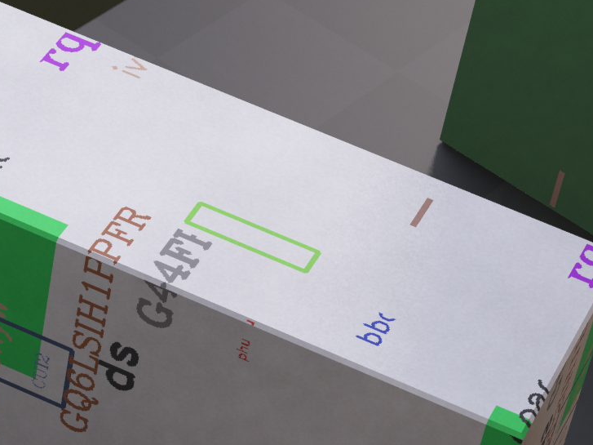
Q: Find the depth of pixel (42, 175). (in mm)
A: 583 mm.
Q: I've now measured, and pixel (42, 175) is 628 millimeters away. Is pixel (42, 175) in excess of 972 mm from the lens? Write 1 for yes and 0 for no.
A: 0
